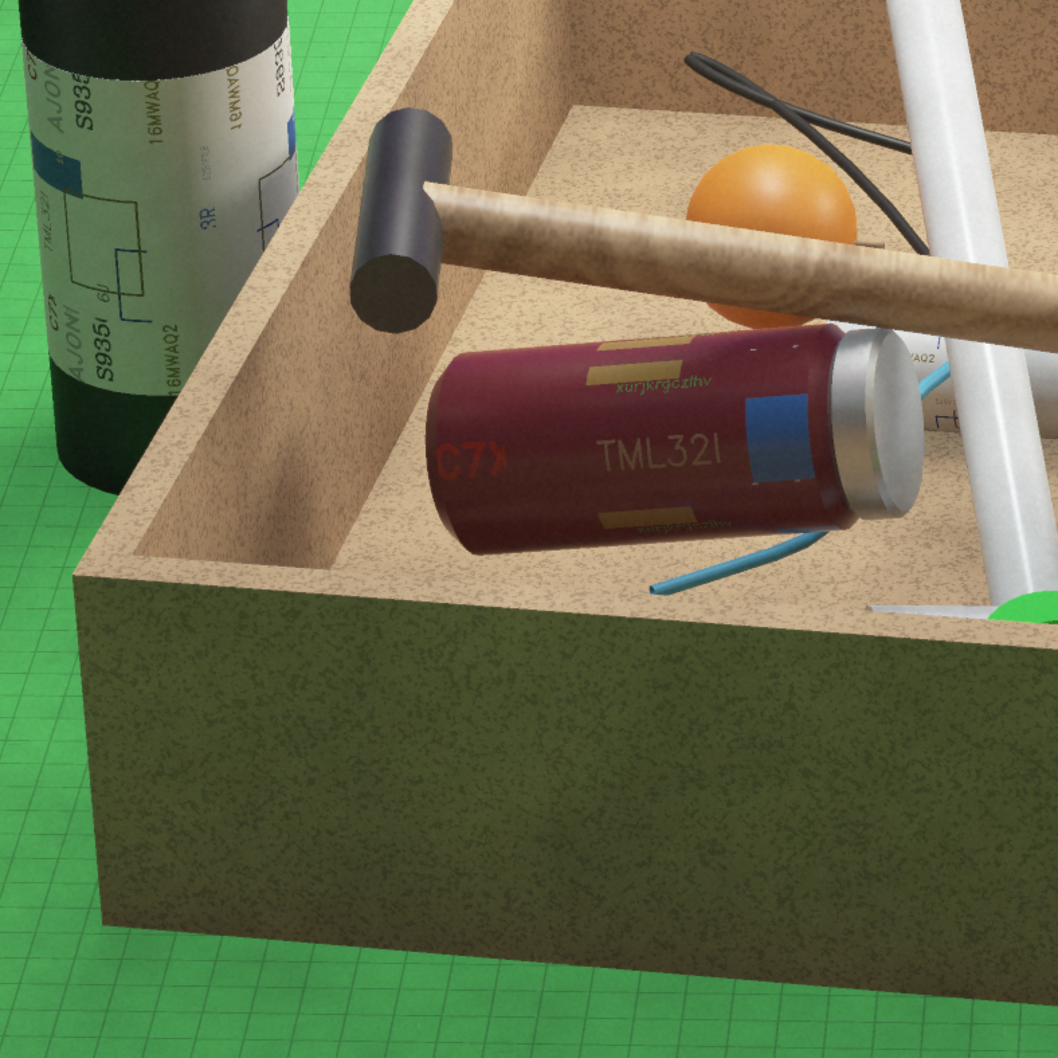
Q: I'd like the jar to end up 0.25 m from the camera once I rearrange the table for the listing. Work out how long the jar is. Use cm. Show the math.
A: Depth ~ 200.8 cm
Edges: (425, 456), (922, 420)
Span in pixels = sqrt((922 - 425)**2 + (456 - 420)**2) = 498 px
Focal length ~ 6350 px
True span = depth * span in pixels / focal length = 200.8 * 498 / 6350 = 15.7 cm
